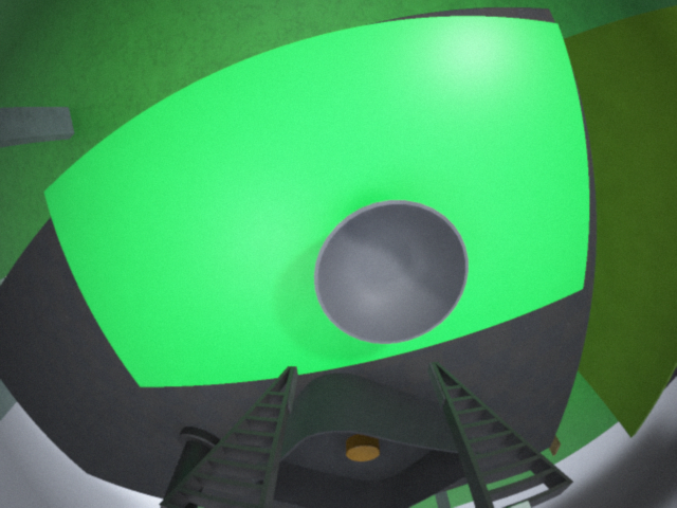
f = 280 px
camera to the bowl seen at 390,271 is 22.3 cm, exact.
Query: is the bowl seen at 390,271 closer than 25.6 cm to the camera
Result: Yes.
